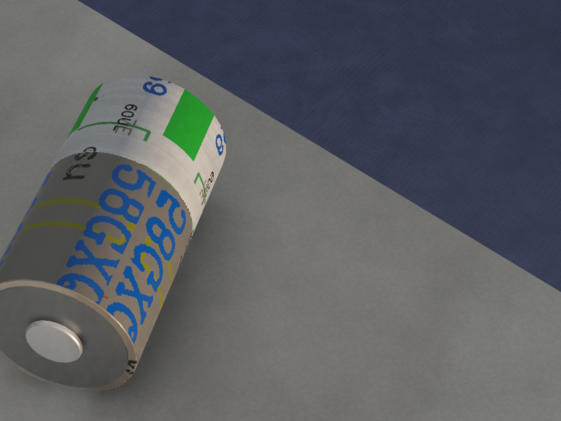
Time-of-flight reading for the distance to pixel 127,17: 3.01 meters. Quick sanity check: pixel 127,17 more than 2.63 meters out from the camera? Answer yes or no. Yes
